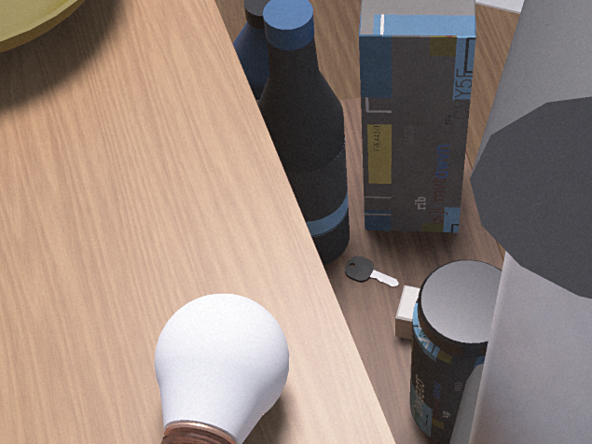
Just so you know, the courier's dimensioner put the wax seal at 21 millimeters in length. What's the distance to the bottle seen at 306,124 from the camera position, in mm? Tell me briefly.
Maybe 681 millimeters.

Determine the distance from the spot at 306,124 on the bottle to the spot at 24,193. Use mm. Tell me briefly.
The distance is about 261 millimeters.

